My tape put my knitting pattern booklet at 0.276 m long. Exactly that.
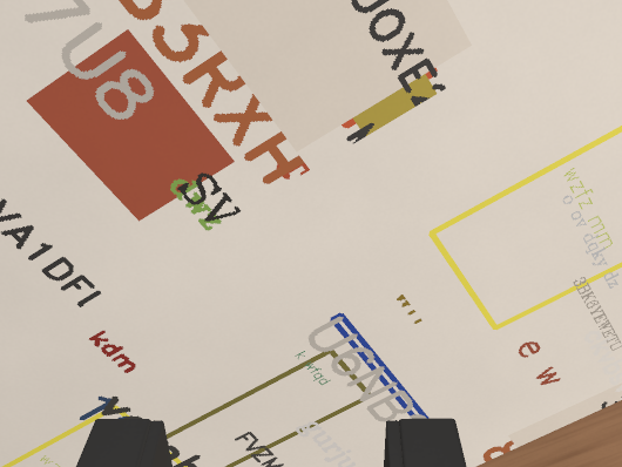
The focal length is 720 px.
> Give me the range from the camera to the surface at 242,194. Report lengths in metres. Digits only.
0.166
